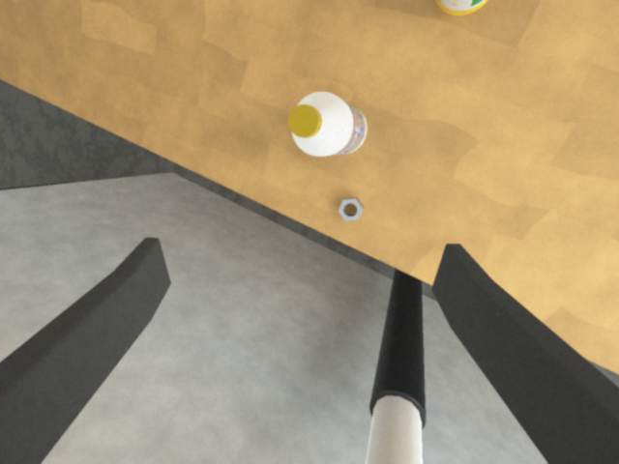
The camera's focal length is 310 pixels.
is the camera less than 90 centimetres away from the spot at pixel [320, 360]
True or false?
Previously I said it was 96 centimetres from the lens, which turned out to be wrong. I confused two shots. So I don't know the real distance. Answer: True
